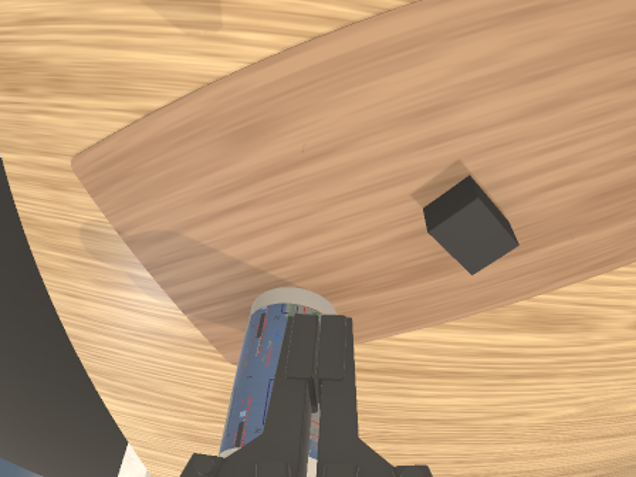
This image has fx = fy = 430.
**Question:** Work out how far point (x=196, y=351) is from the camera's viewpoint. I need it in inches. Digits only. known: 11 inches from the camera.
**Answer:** 11

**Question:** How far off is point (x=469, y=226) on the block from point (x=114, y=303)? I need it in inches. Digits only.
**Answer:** 9

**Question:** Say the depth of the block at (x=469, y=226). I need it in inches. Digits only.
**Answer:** 7

